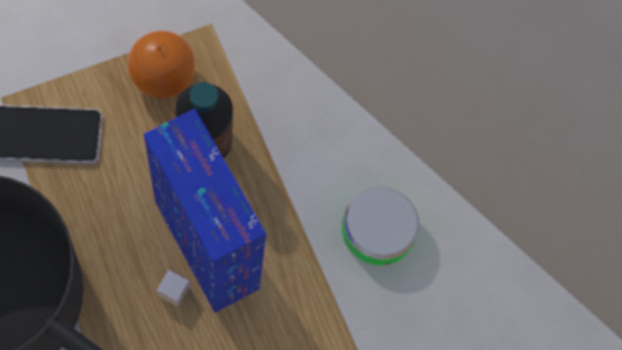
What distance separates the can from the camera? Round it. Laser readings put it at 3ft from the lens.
The depth is 3ft.

